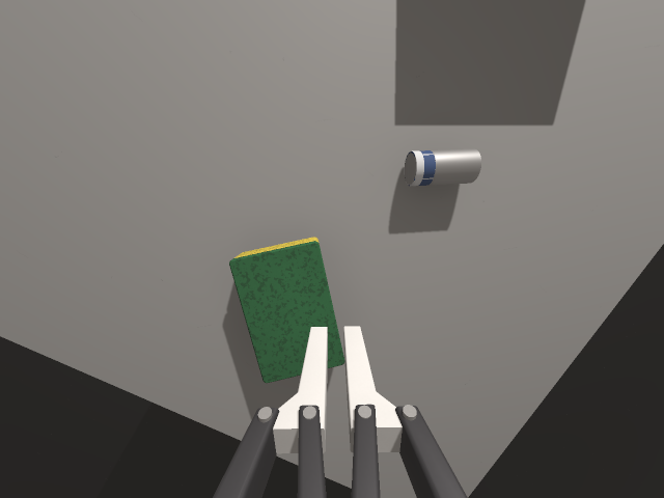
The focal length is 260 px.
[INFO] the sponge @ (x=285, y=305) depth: 7.5 inches.
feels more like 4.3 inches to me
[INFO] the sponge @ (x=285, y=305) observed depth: 7.5 inches.
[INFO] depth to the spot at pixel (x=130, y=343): 8.6 inches.
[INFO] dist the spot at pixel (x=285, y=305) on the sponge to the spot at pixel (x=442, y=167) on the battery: 6.1 inches.
